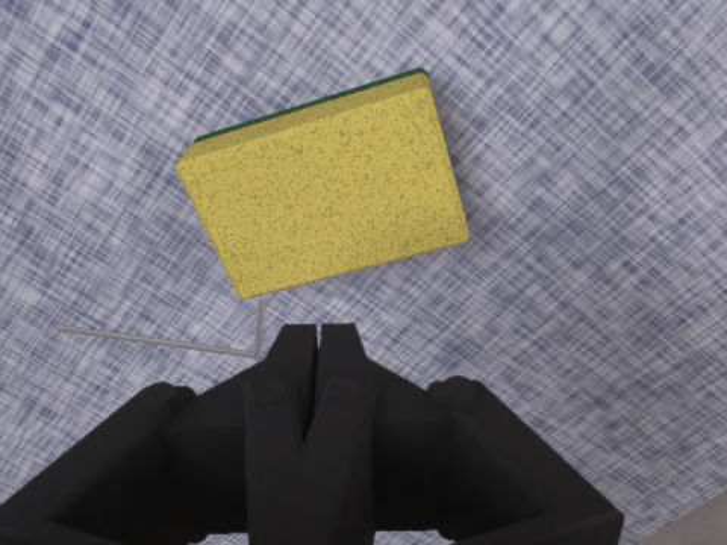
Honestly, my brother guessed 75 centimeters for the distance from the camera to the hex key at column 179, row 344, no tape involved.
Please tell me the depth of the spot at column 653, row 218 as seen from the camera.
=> Roughly 24.7 centimeters
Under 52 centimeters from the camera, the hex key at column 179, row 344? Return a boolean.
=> True
